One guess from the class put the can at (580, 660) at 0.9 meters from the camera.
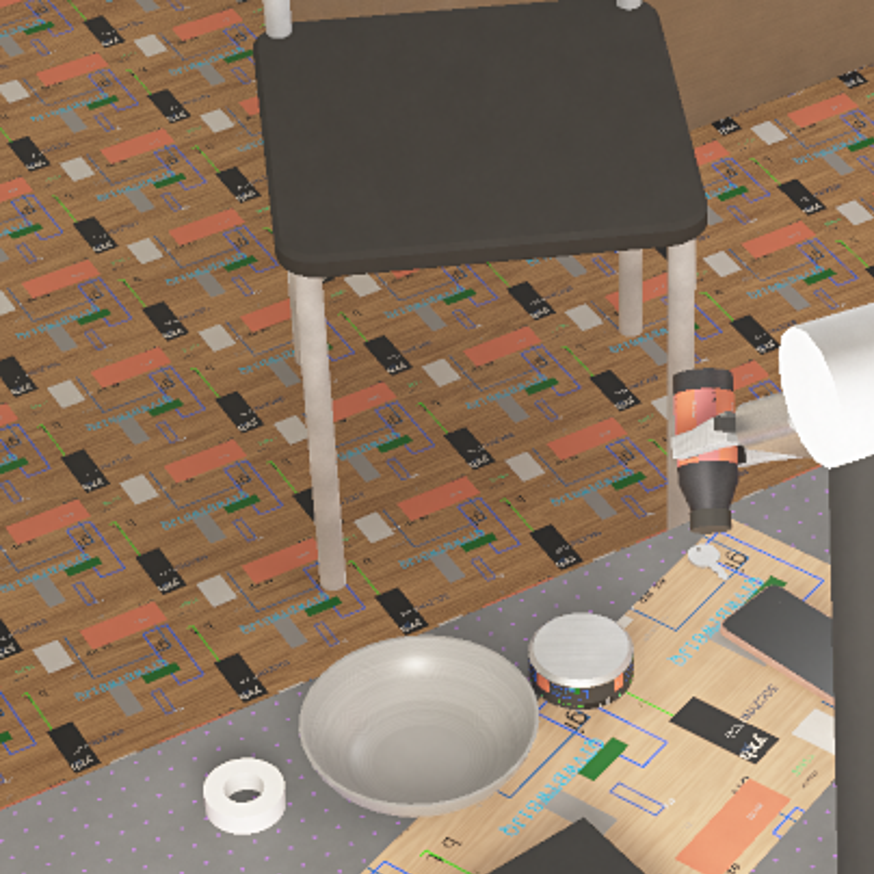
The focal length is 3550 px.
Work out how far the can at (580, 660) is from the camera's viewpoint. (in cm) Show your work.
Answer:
Actual size ≈ 8.3 cm
Edges: (528, 661), (632, 661)
Size in pixels = 632 - 528 = 104 px
Depth = focal length × actual size / size in pixels = 3550 × 8.3 / 104 = 283.3 cm
